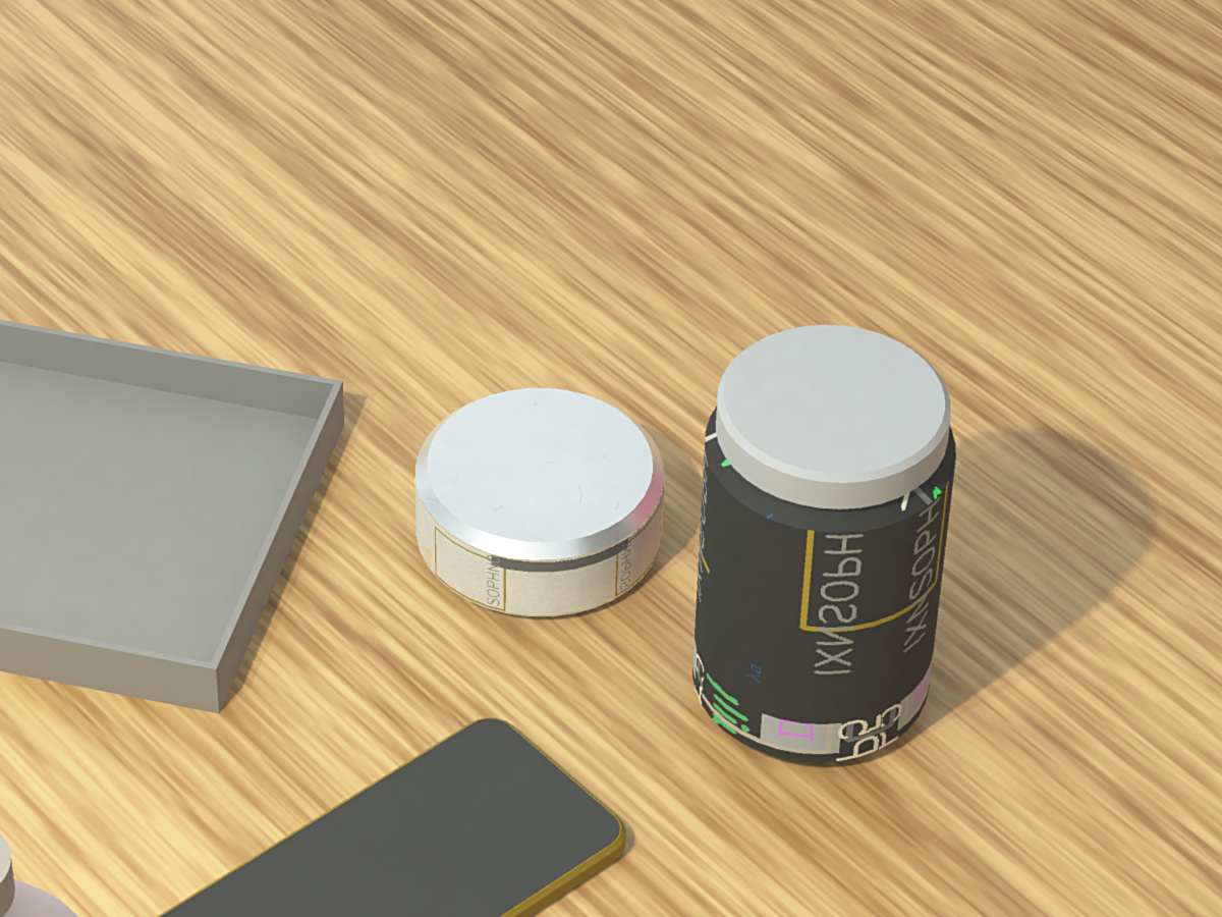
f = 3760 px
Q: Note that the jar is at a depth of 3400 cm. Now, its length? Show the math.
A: 3400 cm can't be right, so I'll go by the picture.
Depth ≈ 120.2 cm
Edge pixels: (813, 762), (837, 325)
Apparent size = √((837 - 813)² + (762 - 325)²) = 438 px
Physical size = depth · apparent size / focal length = 120.2 · 438 / 3760 = 14.0 cm
